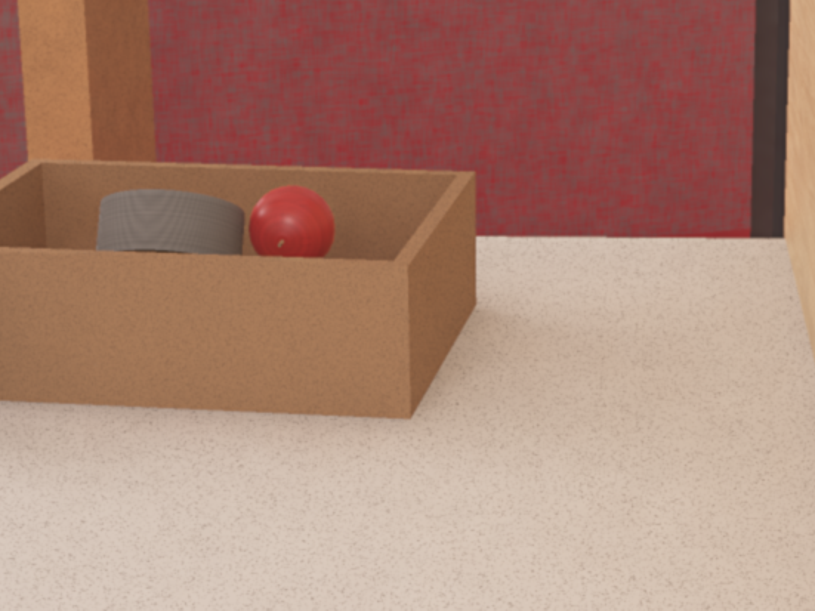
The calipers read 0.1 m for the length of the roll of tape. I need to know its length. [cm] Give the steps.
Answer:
Actual span ≈ 10.0 cm (given)
So the length is 10.0 cm.
